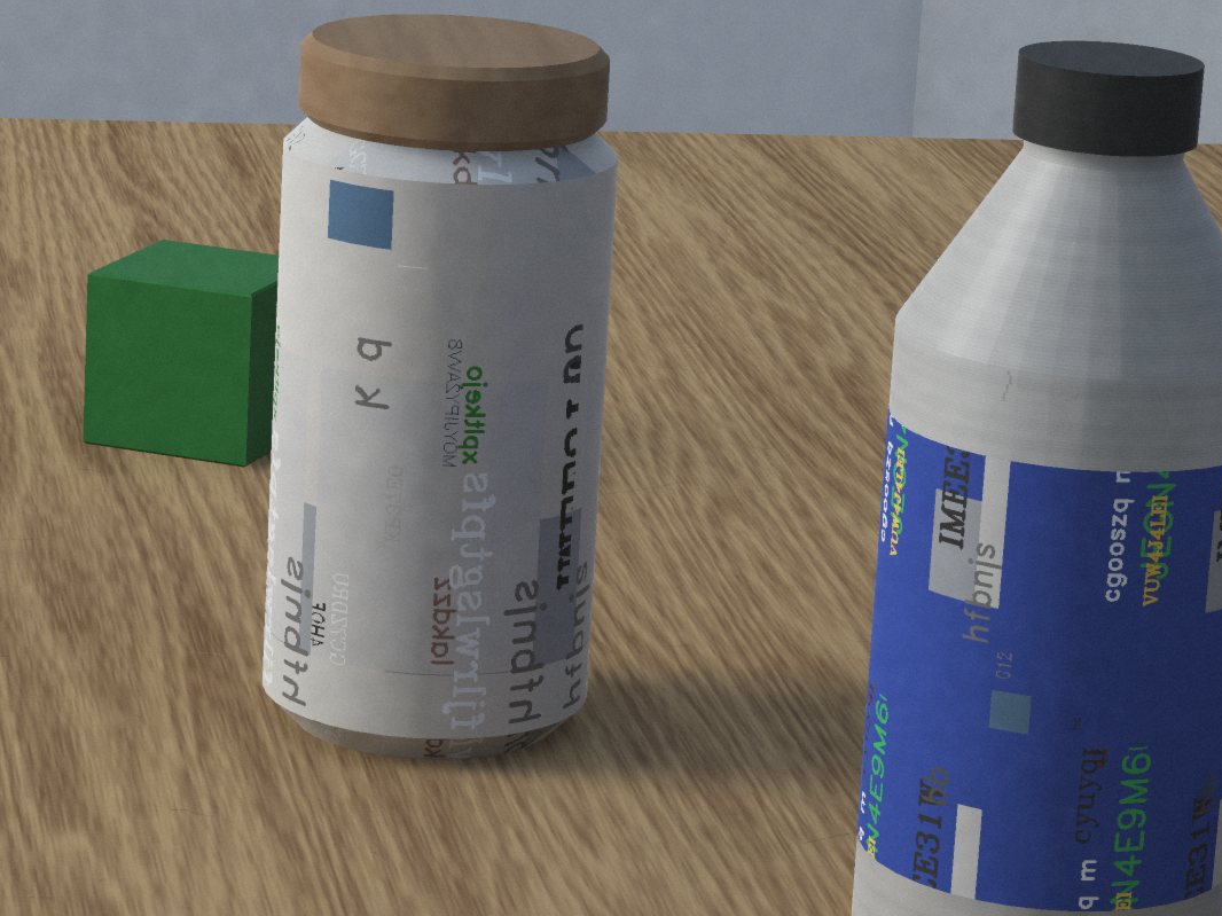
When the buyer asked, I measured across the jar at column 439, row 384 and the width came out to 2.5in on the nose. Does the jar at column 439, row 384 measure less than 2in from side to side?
no
